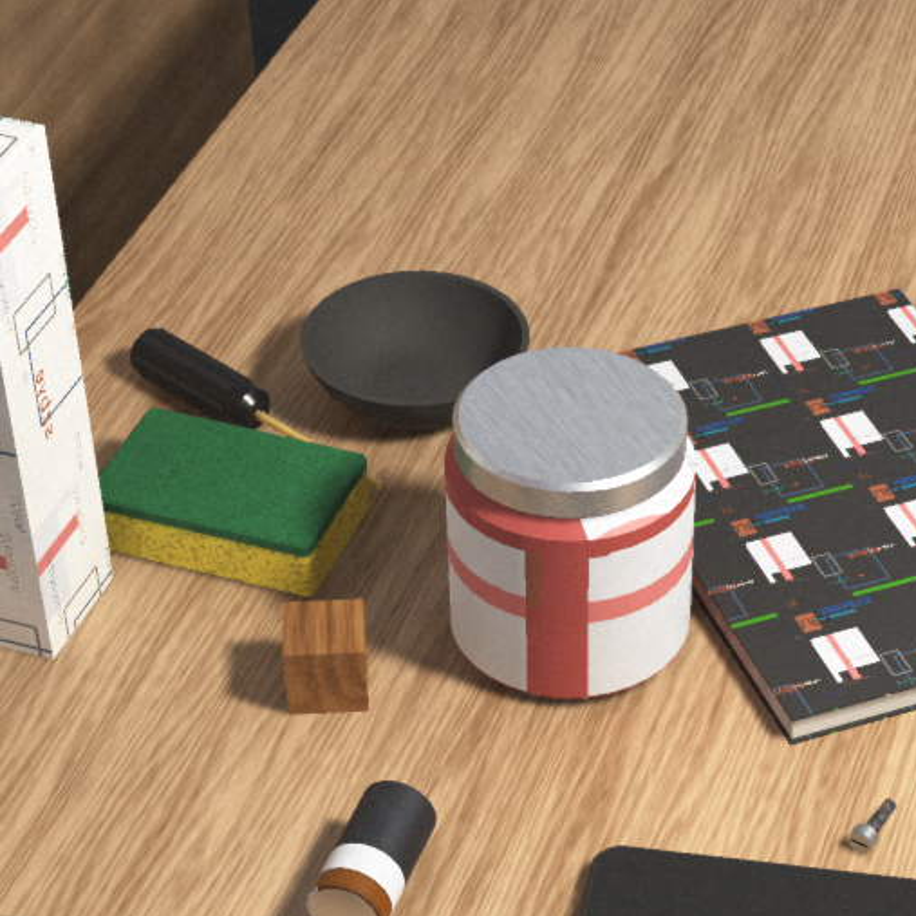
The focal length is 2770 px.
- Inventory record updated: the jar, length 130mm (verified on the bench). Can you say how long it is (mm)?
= 130
